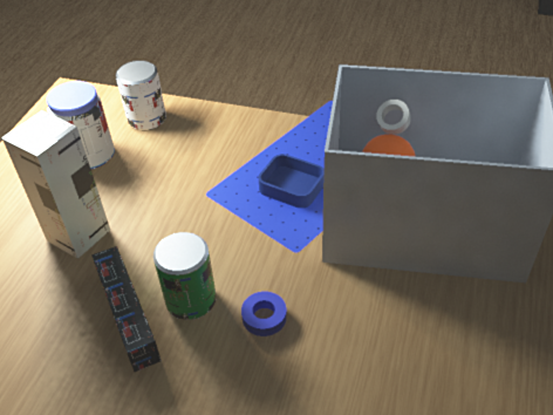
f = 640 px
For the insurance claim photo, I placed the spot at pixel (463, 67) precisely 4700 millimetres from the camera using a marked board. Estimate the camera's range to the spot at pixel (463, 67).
You said it's 4700 millimetres.
